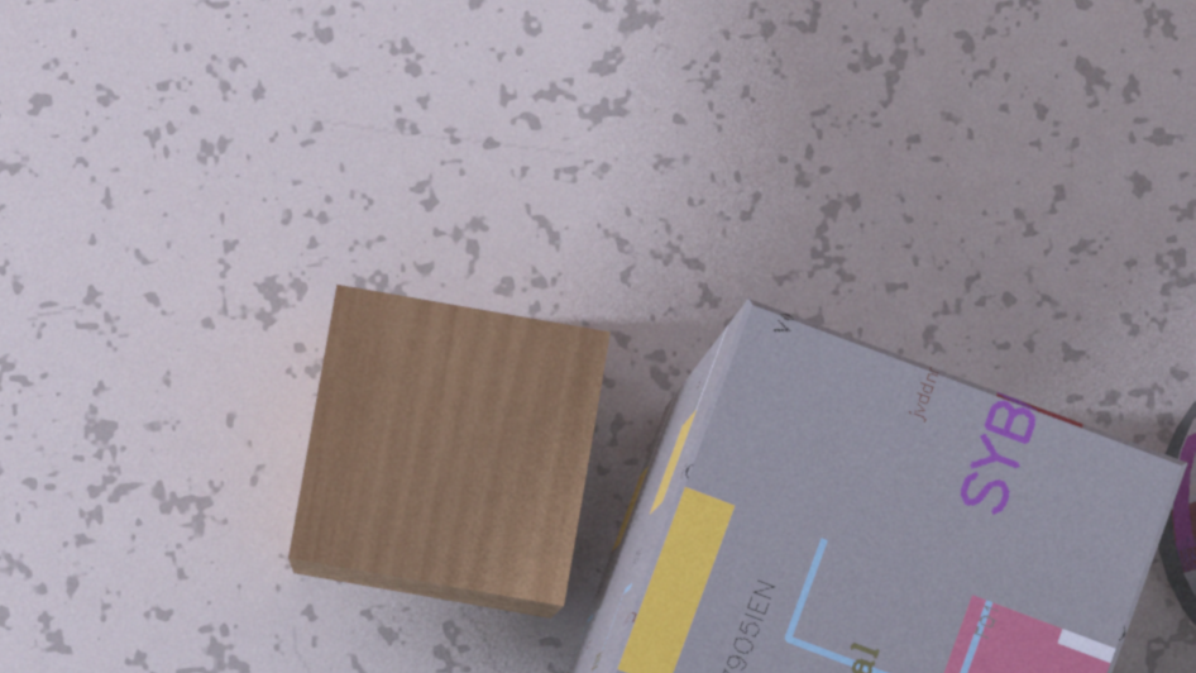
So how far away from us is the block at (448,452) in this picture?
65 centimetres.

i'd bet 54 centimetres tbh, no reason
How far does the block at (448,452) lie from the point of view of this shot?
65 centimetres.

